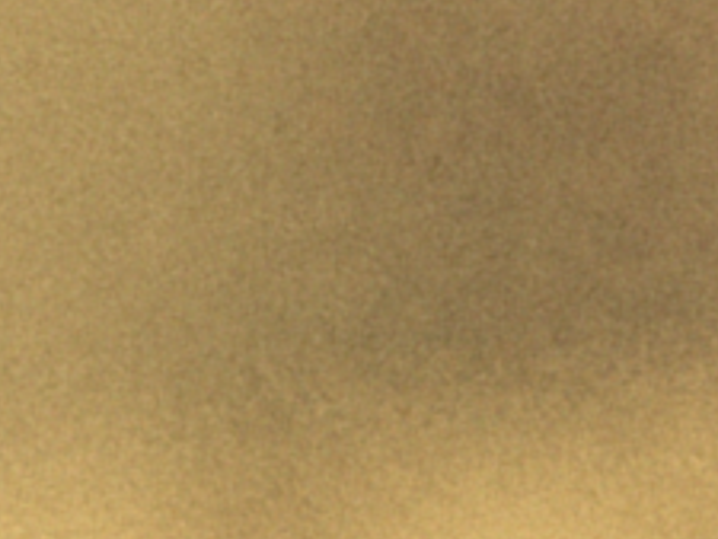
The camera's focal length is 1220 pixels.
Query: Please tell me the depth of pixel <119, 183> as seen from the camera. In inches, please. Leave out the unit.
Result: 3.8
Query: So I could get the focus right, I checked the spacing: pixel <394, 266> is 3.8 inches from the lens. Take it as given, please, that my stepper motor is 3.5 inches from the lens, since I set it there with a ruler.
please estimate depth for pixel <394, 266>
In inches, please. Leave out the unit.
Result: 3.8
